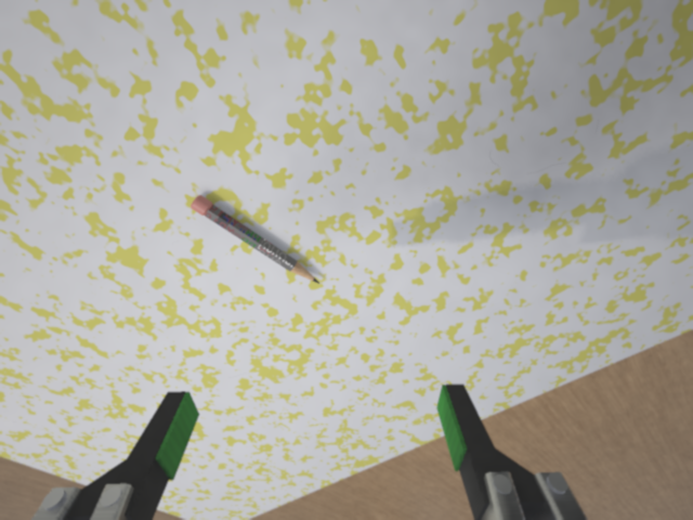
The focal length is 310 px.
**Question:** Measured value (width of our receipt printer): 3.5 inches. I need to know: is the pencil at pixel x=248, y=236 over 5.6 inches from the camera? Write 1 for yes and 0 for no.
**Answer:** 1

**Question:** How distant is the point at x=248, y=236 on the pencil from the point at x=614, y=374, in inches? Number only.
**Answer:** 65.9

